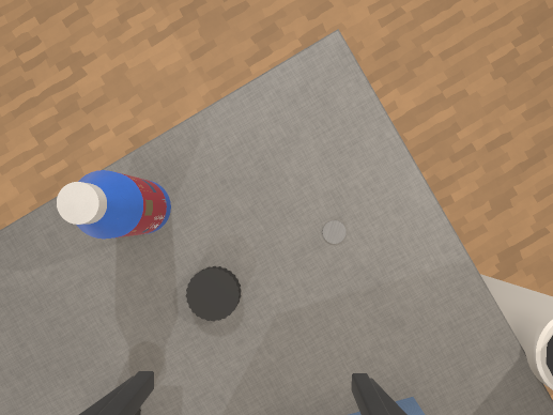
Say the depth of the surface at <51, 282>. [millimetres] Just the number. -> 431
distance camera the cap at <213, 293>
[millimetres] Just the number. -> 407
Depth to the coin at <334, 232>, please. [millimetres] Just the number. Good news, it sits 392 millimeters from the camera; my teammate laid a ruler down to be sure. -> 392
